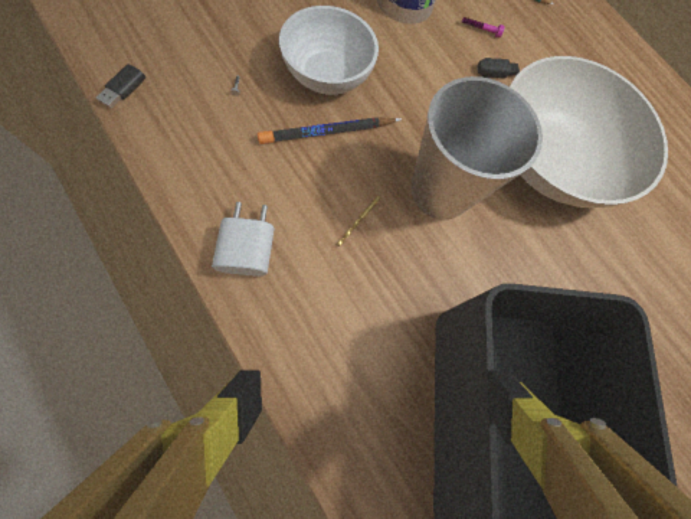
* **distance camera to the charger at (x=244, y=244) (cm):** 25.6
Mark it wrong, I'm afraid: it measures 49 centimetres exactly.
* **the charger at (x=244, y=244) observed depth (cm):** 49
